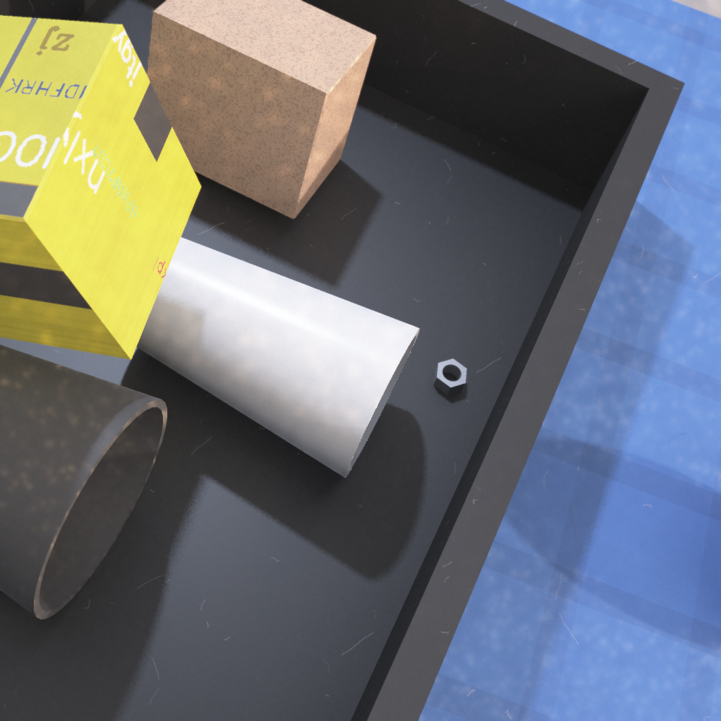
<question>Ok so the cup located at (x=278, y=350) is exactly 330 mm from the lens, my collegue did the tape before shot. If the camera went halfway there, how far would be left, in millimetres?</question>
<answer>165 mm.</answer>
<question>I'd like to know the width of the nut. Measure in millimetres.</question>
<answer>Around 12 mm.</answer>
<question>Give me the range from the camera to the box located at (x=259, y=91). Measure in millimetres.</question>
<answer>Around 377 mm.</answer>
